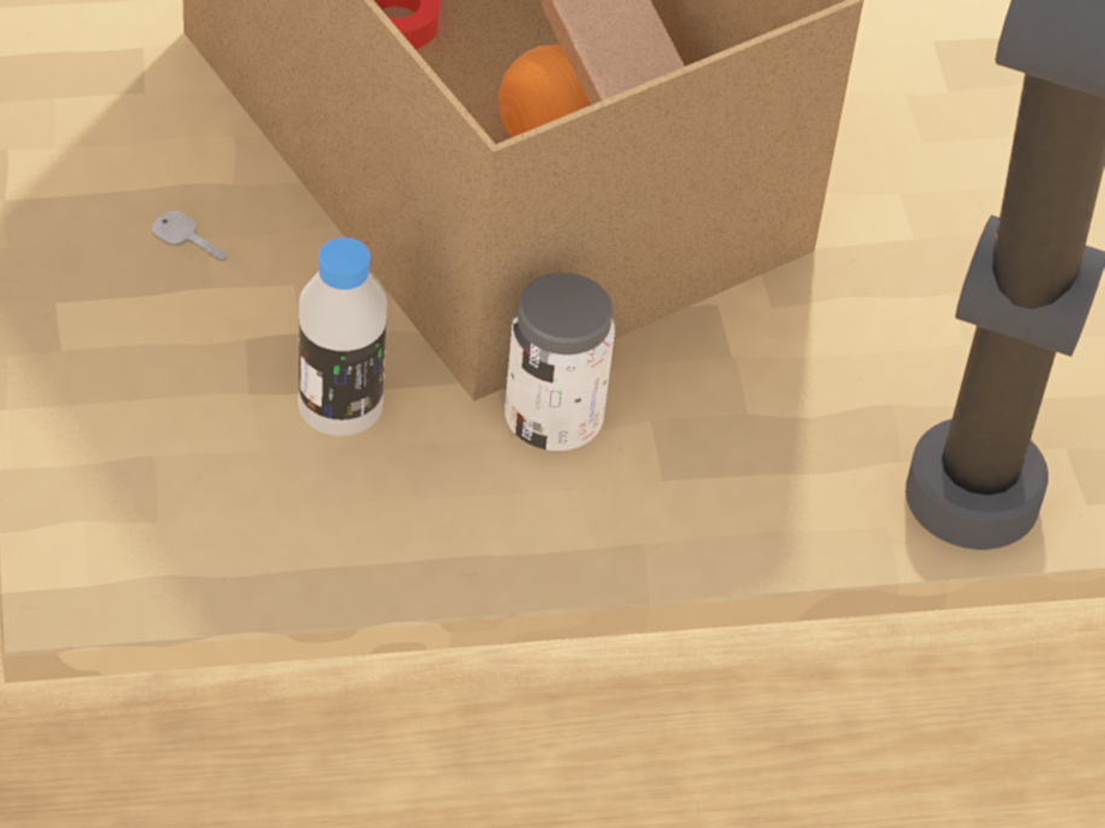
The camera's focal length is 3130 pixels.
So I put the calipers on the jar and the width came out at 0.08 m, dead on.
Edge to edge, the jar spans 0.08 m.
